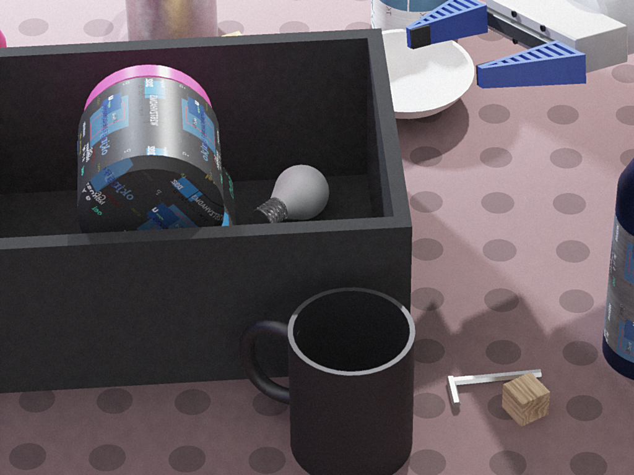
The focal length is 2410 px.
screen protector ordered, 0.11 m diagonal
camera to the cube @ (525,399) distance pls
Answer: Approximately 1.47 m.
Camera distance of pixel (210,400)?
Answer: Approximately 1.5 m.
